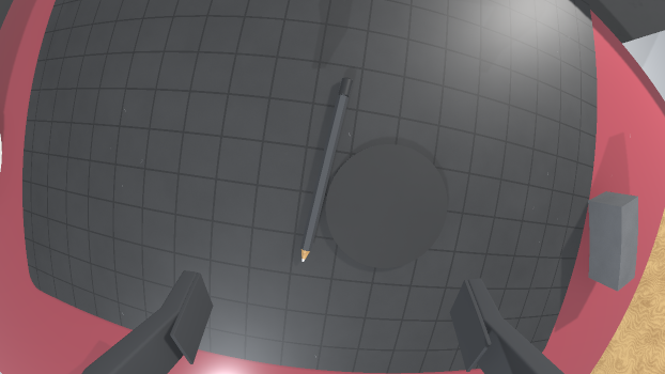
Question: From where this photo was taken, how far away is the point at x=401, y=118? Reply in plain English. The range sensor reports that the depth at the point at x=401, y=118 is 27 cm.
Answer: The stated value is 27 cm.

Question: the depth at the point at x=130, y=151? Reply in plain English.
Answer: Depth: 25.9 cm.

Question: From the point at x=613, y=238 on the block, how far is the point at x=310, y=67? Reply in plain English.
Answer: I get 39.8 cm.

